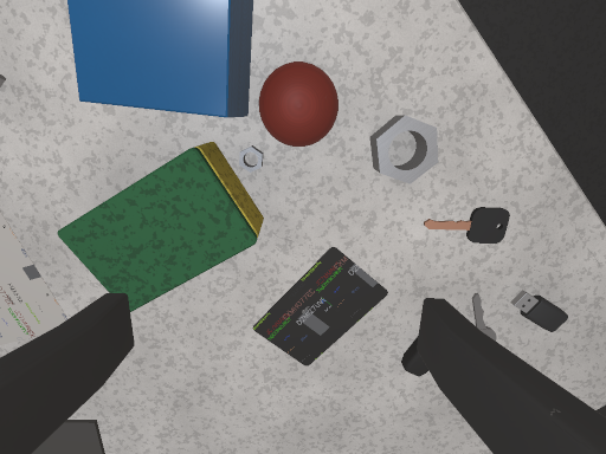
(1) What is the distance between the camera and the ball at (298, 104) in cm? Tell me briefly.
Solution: Somewhere near 14.1 cm.
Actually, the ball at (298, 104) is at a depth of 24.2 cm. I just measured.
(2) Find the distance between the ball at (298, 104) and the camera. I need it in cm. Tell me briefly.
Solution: 24.2 cm, as you mentioned.
